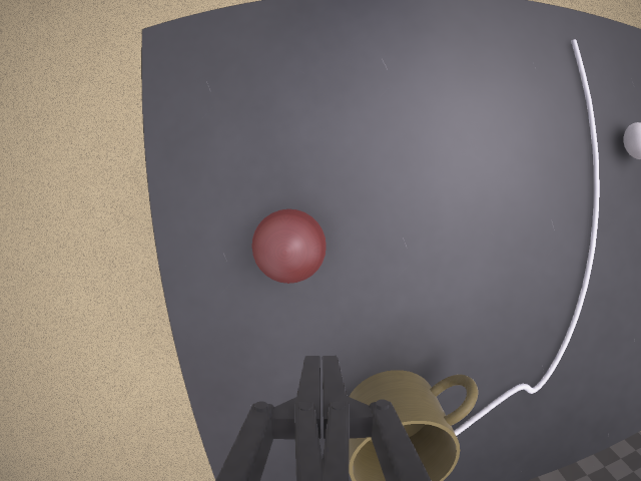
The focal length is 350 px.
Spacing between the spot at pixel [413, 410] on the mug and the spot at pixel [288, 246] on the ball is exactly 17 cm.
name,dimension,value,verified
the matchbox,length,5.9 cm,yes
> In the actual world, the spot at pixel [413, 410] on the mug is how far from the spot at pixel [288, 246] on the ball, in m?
The vector from the spot at pixel [413, 410] on the mug to the spot at pixel [288, 246] on the ball has a length of 0.17 m.
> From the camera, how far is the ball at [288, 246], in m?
The range from the camera to the ball at [288, 246] is 0.258 m.
